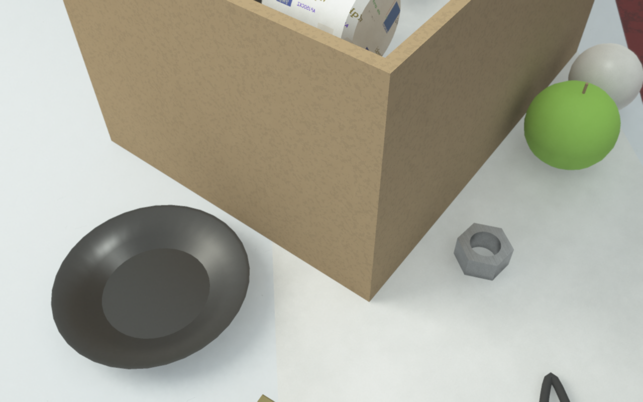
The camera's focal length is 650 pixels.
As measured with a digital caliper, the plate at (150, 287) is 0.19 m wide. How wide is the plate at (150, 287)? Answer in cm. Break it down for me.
True span = 19.0 cm (your figure)
There's nothing to calculate: the width is 19.0 cm.
